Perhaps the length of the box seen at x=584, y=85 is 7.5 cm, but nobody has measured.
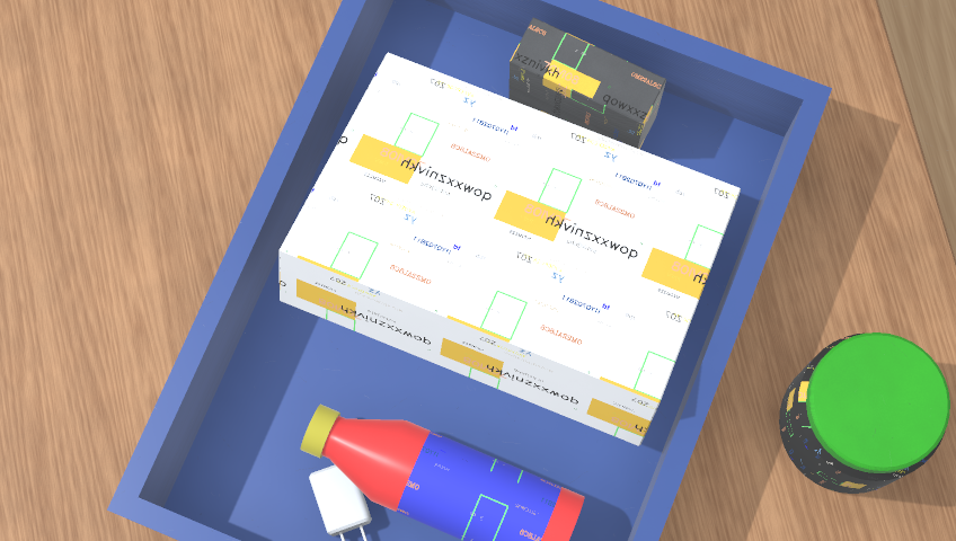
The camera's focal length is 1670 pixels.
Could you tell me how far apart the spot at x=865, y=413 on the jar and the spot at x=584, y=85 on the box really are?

25.9 cm

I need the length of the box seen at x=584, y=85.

9.5 cm

